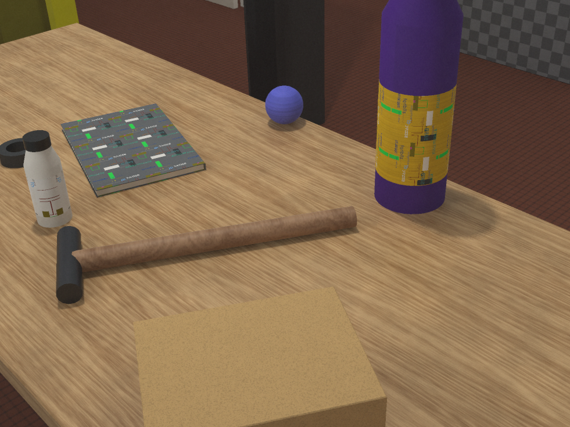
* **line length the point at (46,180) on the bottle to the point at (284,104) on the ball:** 369mm
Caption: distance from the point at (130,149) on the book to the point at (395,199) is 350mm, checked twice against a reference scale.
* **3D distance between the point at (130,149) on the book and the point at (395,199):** 350mm
